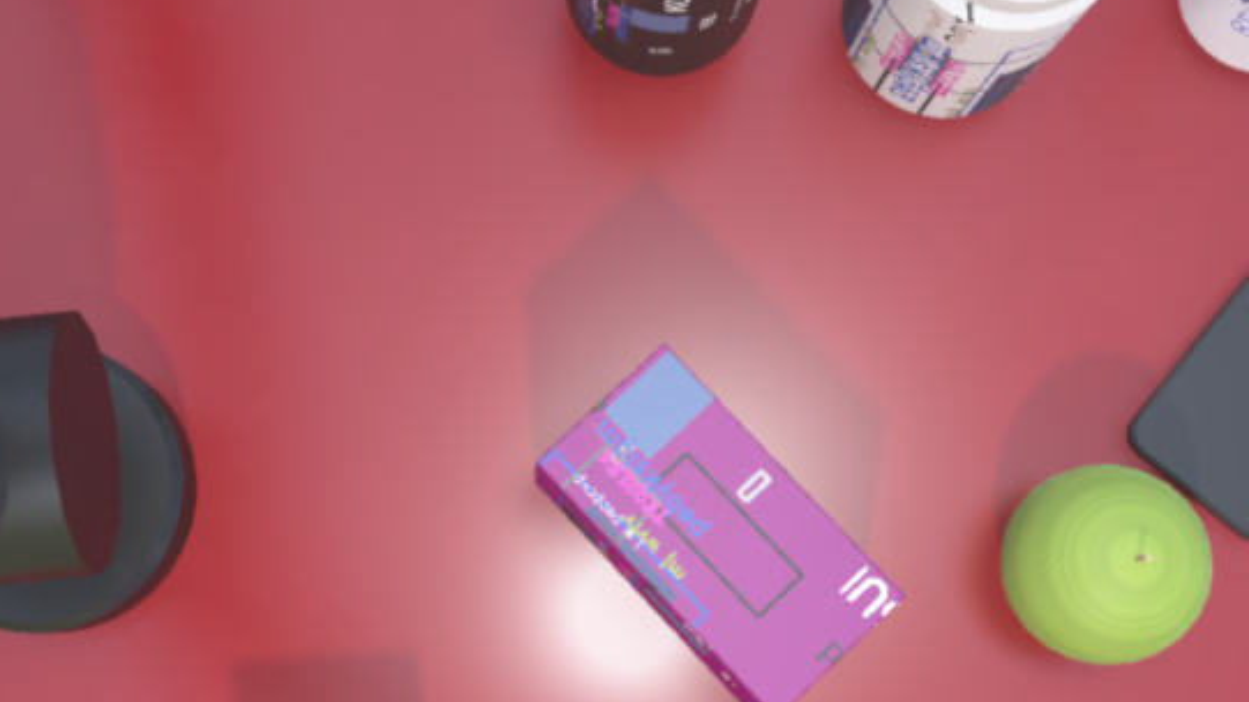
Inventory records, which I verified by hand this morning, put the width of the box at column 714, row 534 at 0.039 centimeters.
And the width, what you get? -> About 6.7 centimeters, going by the photo. Is 0.039 centimeters a typo?
